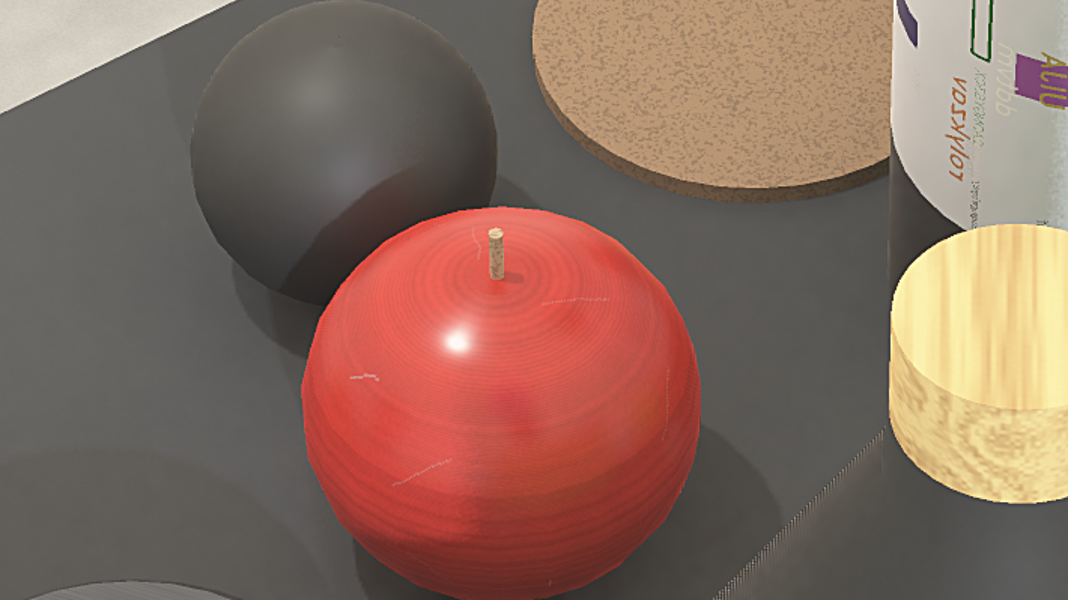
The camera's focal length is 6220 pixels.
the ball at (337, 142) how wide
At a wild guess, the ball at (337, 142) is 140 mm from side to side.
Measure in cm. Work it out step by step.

Distance from the camera ~ 113.5 cm
Edge pixels: (207, 219), (464, 60)
Apparent size = sqrt((464 - 207)**2 + (219 - 60)**2) = 302 px
Physical size = distance from the camera * apparent size / focal length = 113.5 * 302 / 6220 = 5.5 cm
